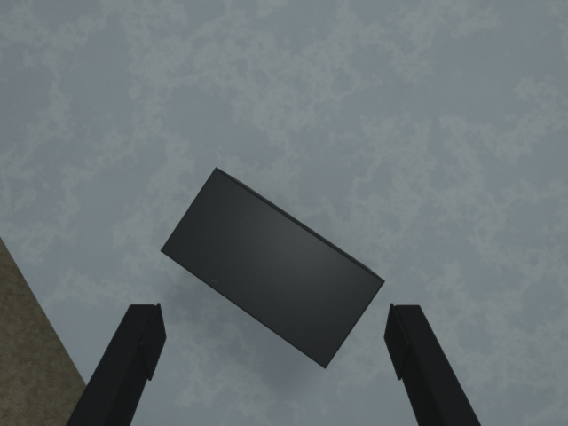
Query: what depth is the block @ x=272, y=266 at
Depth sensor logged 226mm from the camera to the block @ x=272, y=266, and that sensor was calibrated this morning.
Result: 226mm
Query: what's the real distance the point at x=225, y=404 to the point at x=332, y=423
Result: 89mm
